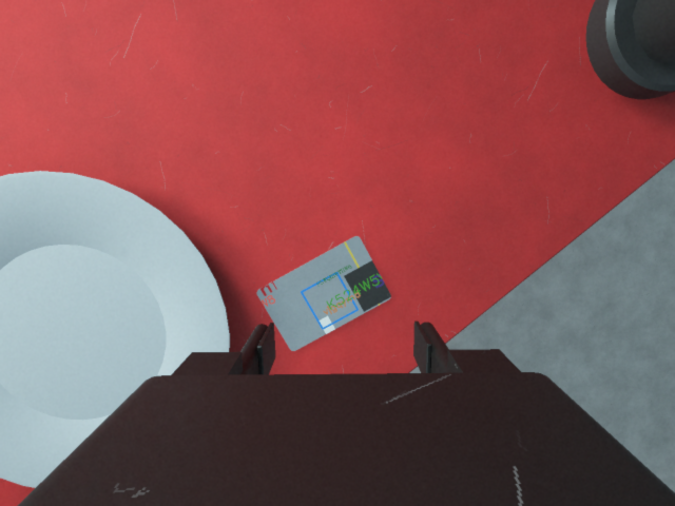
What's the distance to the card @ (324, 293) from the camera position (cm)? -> 25.4 centimetres
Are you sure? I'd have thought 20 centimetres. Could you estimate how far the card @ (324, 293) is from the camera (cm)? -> 25.4 centimetres
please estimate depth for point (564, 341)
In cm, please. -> 97.3 centimetres
